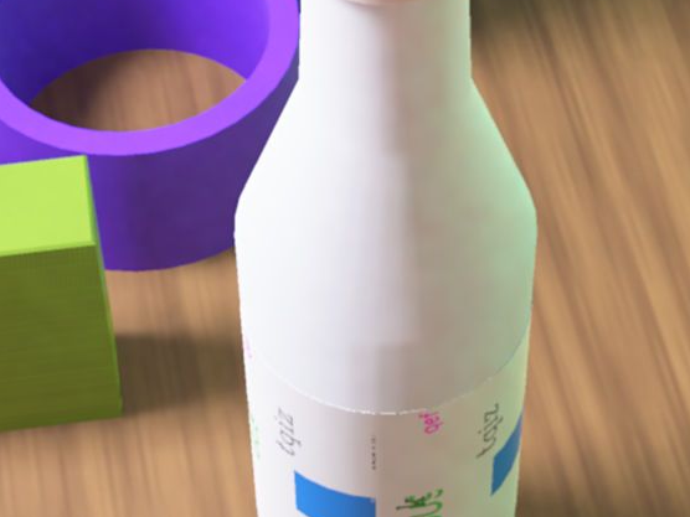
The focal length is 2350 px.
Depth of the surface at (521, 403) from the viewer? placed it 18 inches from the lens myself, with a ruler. 18 inches
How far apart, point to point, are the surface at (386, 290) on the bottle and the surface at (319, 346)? 0.7 inches
